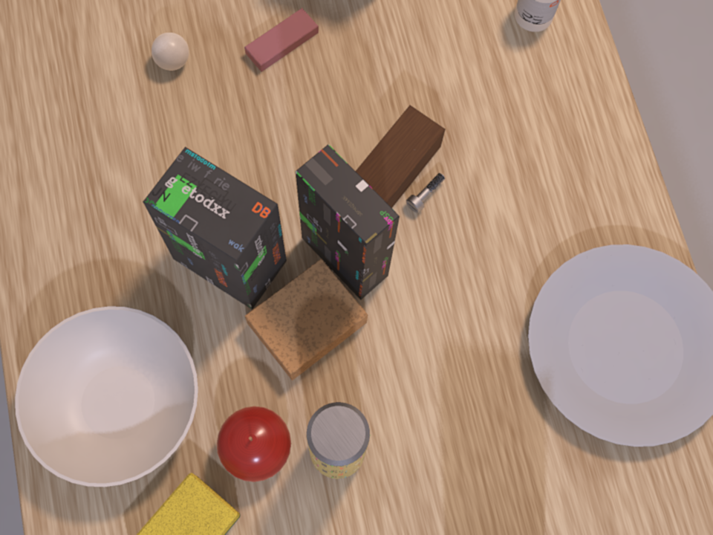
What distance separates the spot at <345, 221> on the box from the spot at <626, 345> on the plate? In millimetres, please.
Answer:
approx 338 mm
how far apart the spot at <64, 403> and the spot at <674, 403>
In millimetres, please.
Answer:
The distance is about 593 mm.
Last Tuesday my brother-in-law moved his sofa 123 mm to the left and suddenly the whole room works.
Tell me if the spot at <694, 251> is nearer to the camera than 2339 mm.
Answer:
yes
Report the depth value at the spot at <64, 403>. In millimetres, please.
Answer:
Looks like 900 mm.
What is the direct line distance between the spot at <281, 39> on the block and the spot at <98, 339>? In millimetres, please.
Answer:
About 377 mm.
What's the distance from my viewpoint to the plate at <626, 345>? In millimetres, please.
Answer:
935 mm.
